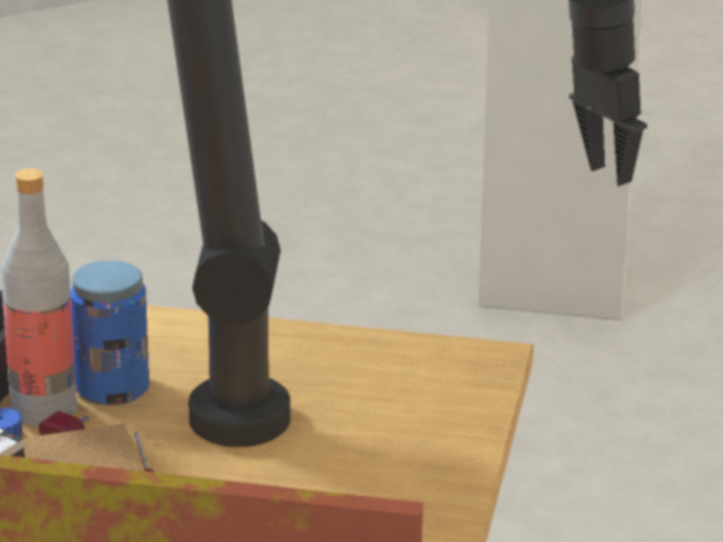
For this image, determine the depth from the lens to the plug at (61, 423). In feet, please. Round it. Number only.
9

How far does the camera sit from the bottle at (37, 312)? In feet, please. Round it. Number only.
9

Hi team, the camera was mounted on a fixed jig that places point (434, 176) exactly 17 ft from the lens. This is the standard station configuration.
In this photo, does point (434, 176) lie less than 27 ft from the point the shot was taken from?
Yes.

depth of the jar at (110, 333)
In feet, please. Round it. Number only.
9

